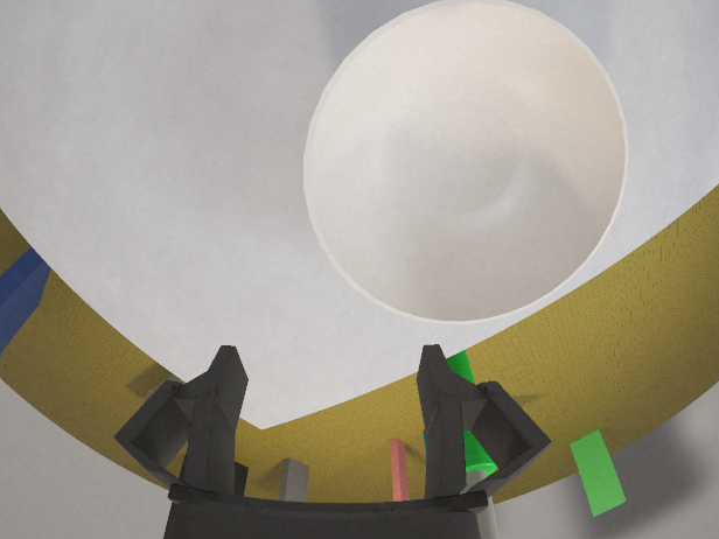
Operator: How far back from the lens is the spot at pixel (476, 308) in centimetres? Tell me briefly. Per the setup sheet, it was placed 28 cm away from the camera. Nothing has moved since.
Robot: Depth: 28 cm.
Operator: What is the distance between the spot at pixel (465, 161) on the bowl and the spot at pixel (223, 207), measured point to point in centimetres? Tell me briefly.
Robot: It comes to 22.7 cm.
